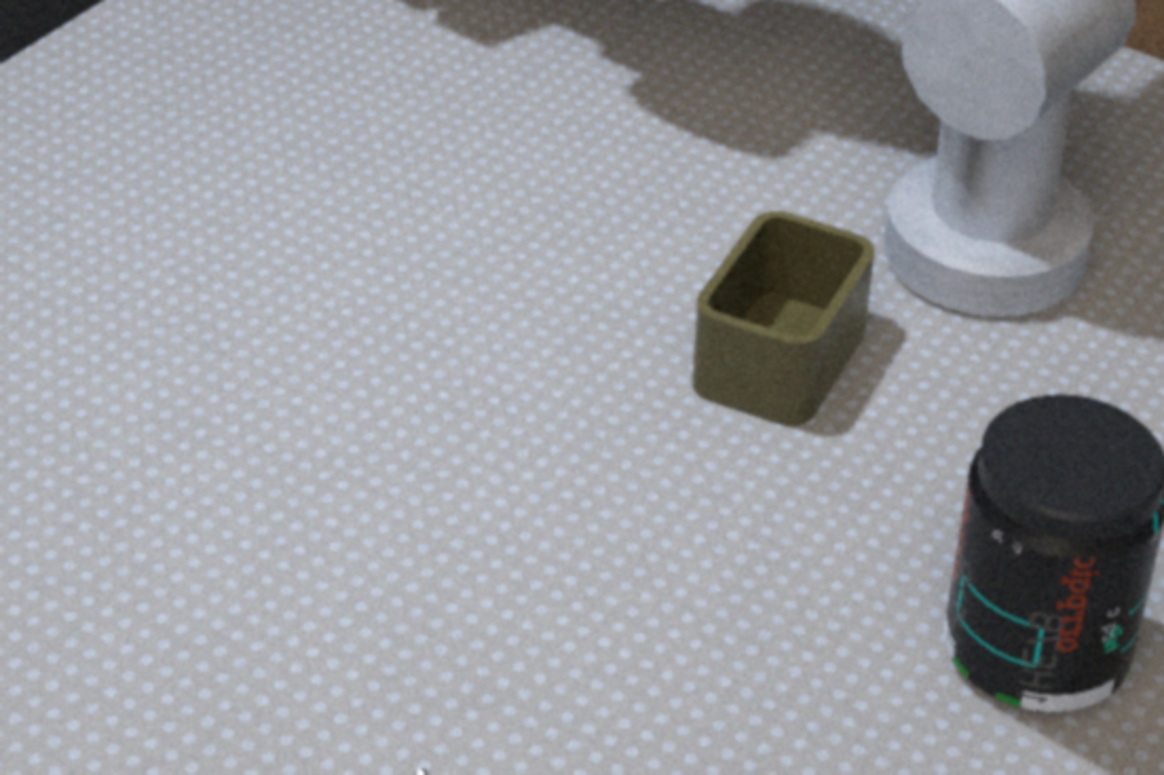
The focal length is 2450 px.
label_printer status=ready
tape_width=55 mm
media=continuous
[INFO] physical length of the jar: 139 mm
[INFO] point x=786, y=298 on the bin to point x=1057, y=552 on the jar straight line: 315 mm
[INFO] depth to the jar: 1018 mm
